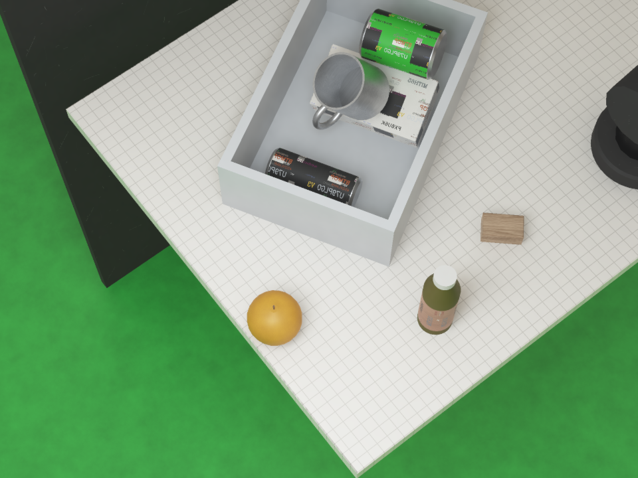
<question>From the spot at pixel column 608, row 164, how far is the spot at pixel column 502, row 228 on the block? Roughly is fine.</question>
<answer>Looks like 0.2m.</answer>
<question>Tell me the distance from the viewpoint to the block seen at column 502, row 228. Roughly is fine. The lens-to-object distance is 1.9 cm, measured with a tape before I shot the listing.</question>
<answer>Roughly 1.9m. The 1.9 cm figure must have the wrong number or unit.</answer>
